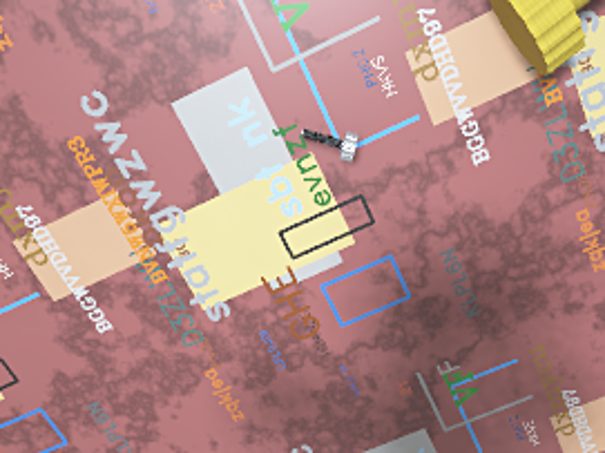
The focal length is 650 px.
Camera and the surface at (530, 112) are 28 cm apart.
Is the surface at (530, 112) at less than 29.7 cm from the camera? Yes
